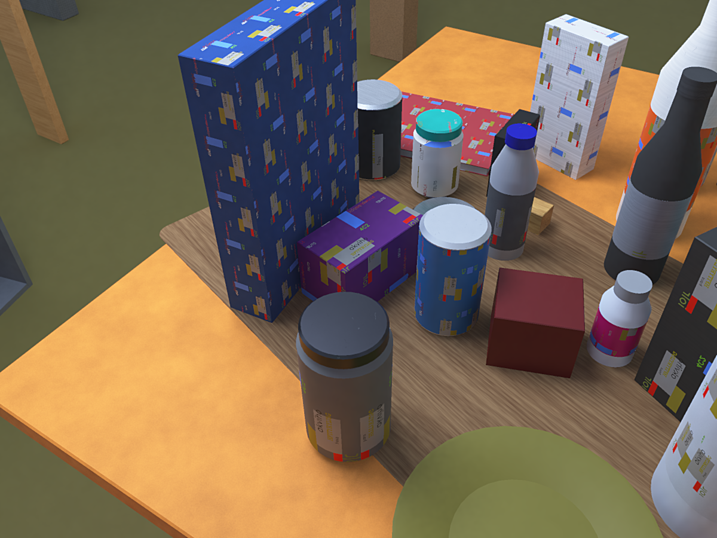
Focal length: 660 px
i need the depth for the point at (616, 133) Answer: 948 millimeters.
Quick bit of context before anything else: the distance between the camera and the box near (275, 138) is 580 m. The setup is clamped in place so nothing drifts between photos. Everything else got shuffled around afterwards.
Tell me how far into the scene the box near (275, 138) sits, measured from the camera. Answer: It looks closer to 581 millimeters, so I'd double-check that 580 m.
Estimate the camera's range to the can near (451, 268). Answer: 603 millimeters.
